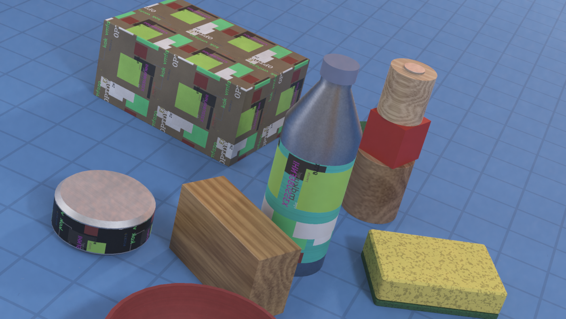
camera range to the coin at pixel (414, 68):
88 cm.
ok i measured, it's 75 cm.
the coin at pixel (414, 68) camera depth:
75 cm.
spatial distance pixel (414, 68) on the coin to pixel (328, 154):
13 cm.
